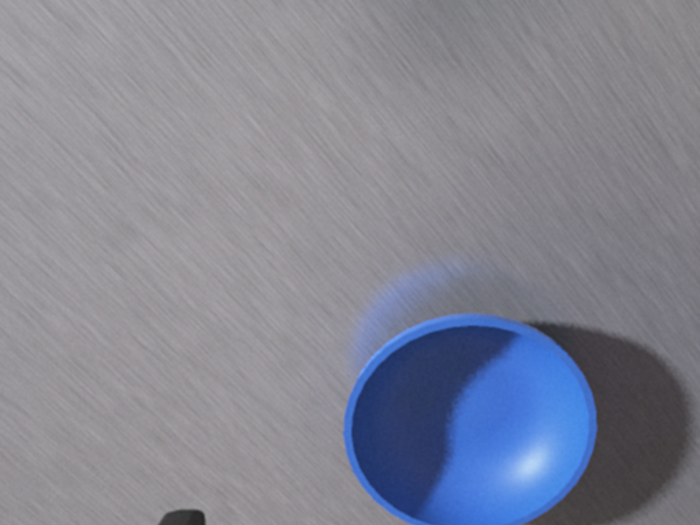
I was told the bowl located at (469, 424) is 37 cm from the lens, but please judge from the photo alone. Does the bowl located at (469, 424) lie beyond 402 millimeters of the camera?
nope
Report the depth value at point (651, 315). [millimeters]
roughly 327 millimeters
